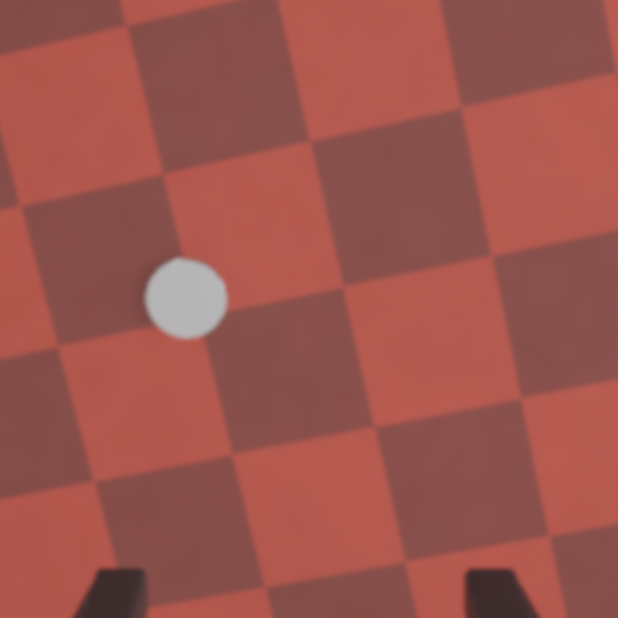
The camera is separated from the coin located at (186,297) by 25.3 centimeters.
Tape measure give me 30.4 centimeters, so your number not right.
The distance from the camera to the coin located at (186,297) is 30.4 centimeters.
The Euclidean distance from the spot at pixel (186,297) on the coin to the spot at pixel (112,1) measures 9.6 centimeters.
